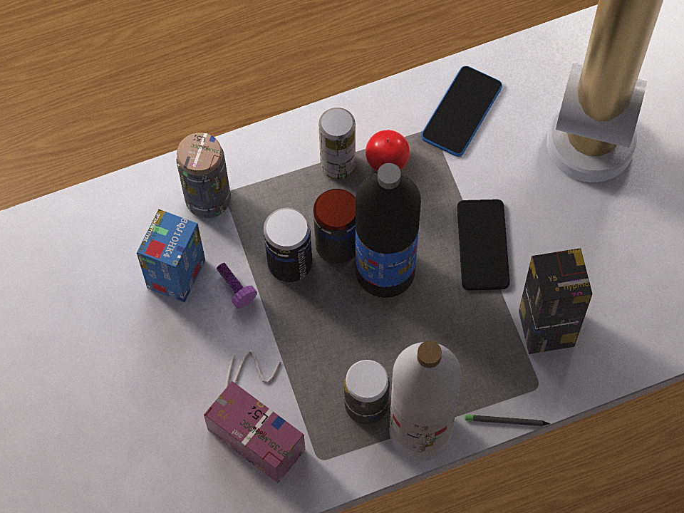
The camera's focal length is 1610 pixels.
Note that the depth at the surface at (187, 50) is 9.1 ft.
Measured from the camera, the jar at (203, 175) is 6.1 ft away.
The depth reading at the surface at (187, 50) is 9.1 ft.
